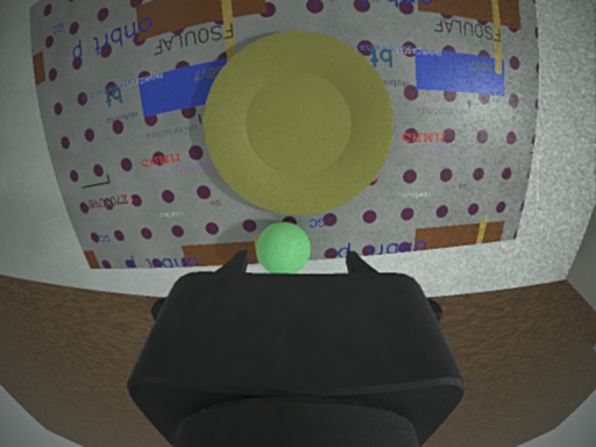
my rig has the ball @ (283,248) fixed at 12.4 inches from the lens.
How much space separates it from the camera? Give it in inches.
12.4 inches.
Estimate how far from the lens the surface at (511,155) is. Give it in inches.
12.6 inches.
